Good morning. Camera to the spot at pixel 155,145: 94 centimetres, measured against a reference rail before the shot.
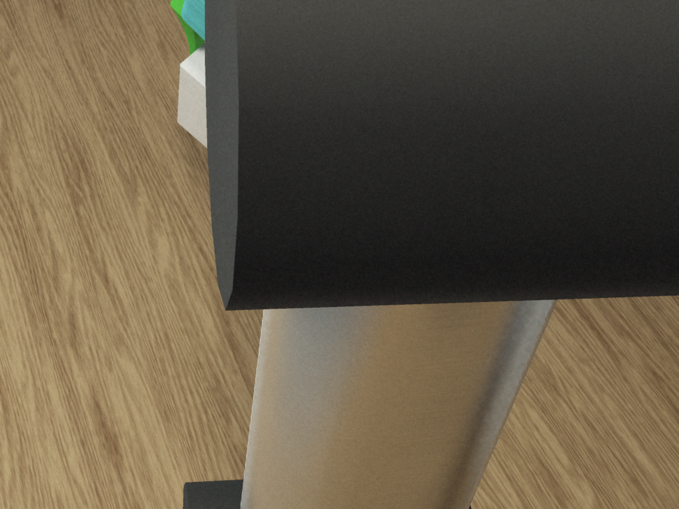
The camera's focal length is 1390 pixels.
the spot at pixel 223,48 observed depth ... 25 centimetres
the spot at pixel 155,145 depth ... 94 centimetres
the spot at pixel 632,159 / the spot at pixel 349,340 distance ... 8 centimetres
